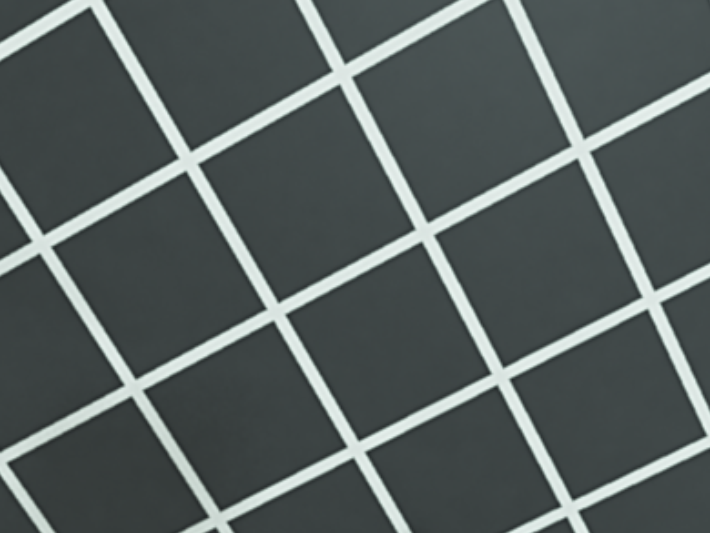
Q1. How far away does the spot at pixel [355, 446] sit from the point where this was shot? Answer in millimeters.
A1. 139 mm

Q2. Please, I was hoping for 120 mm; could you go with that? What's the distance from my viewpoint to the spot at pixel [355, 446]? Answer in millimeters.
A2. 139 mm

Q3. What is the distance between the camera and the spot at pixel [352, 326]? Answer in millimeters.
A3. 135 mm

